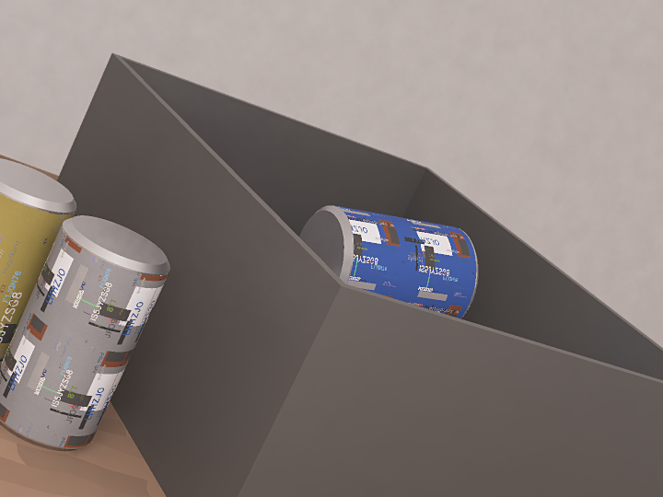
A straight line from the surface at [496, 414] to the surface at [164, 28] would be 2.85 m long.
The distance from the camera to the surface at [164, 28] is 3.58 m.
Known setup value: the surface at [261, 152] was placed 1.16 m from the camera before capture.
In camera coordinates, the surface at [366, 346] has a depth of 0.78 m.
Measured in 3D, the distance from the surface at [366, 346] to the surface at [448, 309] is 0.26 m.
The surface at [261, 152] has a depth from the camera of 1.16 m.
